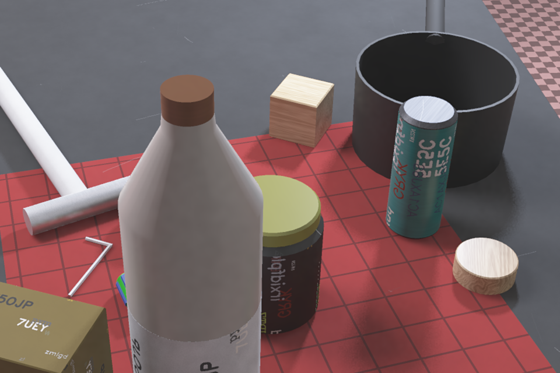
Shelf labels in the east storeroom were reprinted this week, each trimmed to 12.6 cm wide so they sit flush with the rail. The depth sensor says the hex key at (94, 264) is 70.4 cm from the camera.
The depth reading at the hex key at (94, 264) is 70.4 cm.
